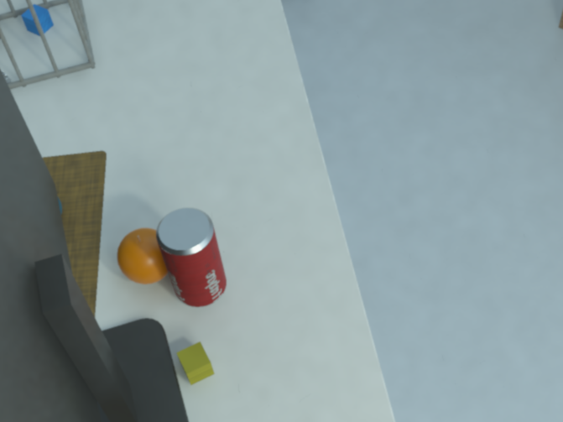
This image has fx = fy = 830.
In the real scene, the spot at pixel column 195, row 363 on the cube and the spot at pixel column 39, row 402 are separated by 35.2 centimeters, point to point.
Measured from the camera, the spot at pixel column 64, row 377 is 70 centimeters away.
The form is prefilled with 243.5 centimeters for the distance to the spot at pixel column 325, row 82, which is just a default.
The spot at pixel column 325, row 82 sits 244.1 centimeters from the camera.
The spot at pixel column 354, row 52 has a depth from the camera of 250.7 centimeters.
